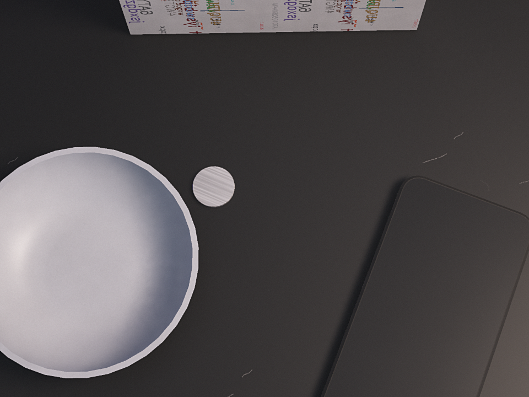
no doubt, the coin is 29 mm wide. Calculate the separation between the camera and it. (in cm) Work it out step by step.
Real size = 2.9 cm (as stated)
Edge pixels: (192, 186), (234, 186)
Size in the image = 234 - 192 = 42 px
Focal length ≈ 1010 px
Depth = focal length · real size / size in the image = 1010 · 2.9 / 42 = 69.7 cm
